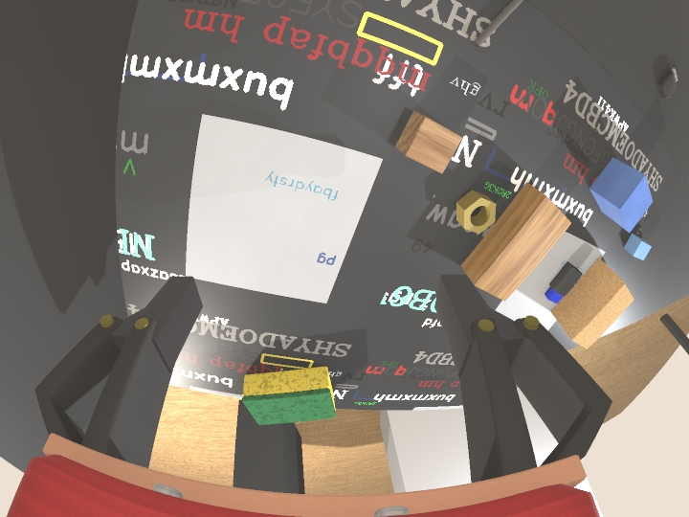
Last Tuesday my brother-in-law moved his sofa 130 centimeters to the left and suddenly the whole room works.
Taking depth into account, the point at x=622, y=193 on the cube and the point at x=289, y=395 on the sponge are 35 centimeters apart.
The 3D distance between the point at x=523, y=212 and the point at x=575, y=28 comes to 15 centimeters.
